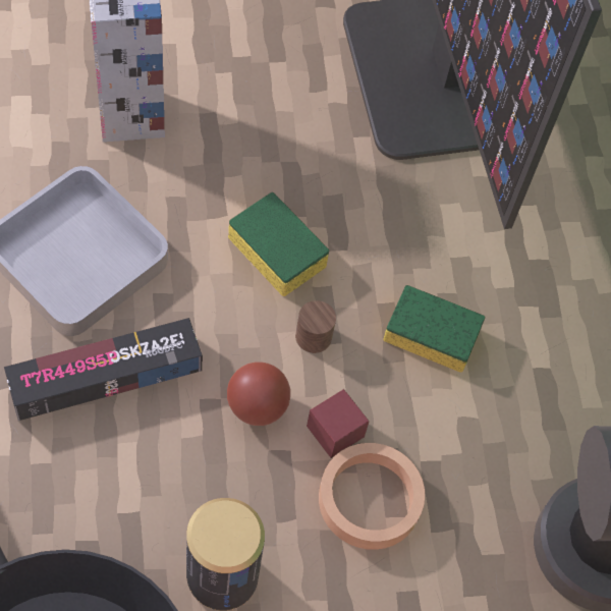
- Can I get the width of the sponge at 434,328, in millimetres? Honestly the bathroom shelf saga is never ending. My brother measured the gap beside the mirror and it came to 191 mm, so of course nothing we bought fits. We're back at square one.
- That'd be about 60 mm.
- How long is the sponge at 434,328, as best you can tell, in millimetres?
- 85 mm.
